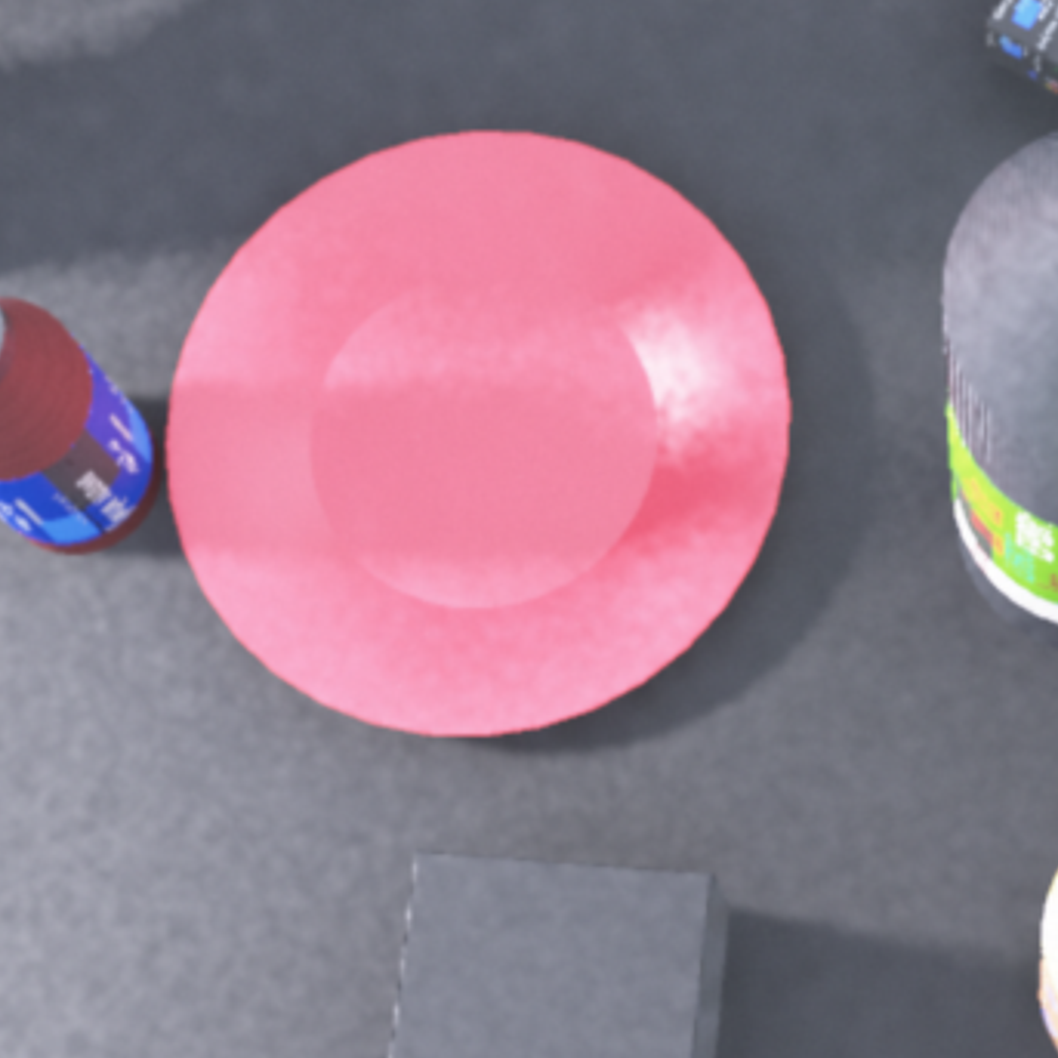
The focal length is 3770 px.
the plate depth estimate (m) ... 1.143
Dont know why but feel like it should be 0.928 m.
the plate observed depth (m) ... 1.143
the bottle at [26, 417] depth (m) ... 1.025
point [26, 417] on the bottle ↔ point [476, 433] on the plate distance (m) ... 0.159
